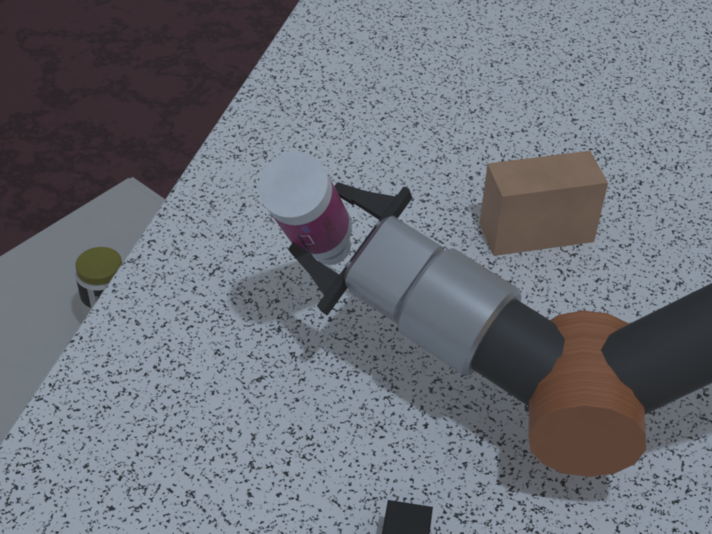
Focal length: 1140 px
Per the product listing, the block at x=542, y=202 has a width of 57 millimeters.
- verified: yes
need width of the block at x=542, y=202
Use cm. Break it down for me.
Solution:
Real size = 5.7 cm, as given
Answer: 5.7 cm
